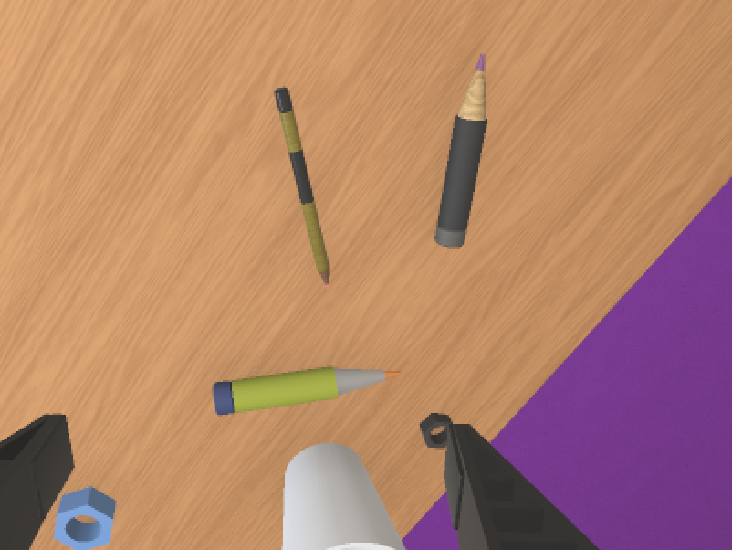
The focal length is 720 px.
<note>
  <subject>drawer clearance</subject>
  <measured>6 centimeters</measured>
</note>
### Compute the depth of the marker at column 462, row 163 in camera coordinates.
The marker at column 462, row 163 sits about 37.1 centimeters away.

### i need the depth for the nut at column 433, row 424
The nut at column 433, row 424 sits about 43.9 centimeters away.

